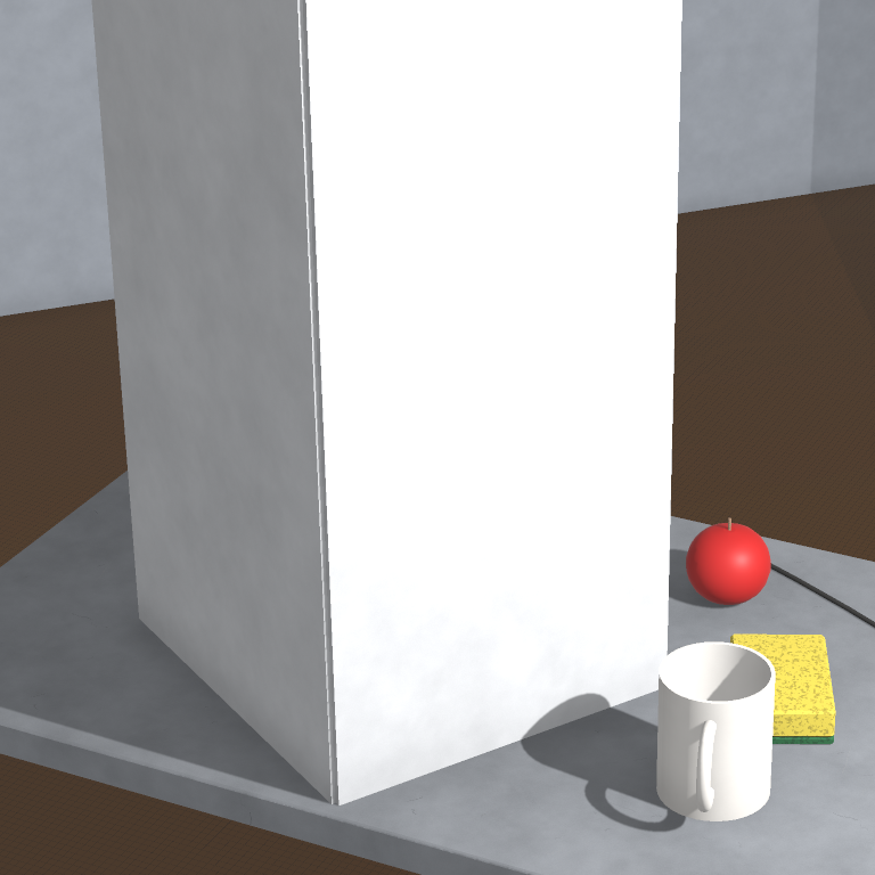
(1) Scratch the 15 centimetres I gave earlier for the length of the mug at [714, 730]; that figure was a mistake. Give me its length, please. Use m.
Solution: about 0.13 meters
